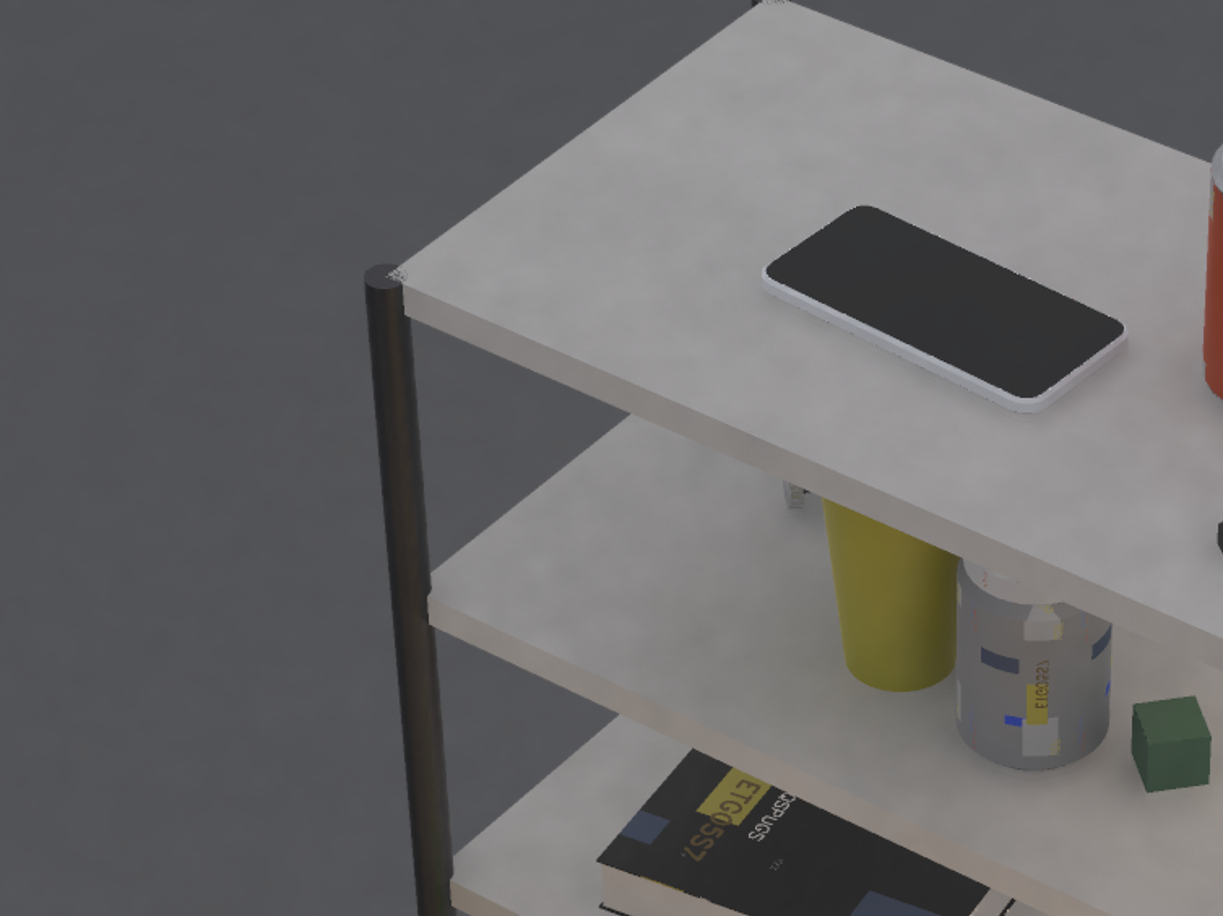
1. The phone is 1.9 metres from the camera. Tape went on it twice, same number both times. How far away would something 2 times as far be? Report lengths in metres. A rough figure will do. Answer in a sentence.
Going by the figure you gave, it's 3.8 metres.
